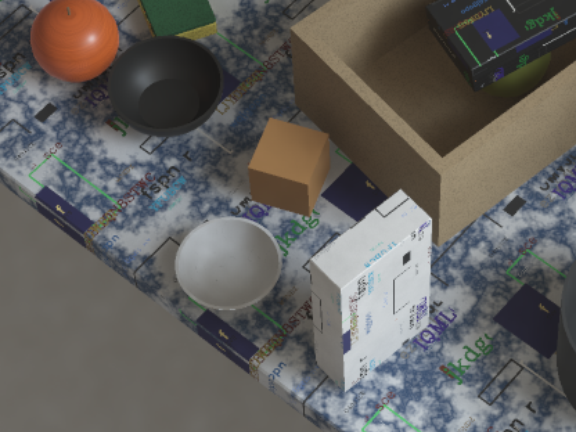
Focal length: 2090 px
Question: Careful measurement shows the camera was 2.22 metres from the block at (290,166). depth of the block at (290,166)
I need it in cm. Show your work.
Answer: Depth ≈ 222.0 cm (your figure)
So the depth is 222.0 cm.
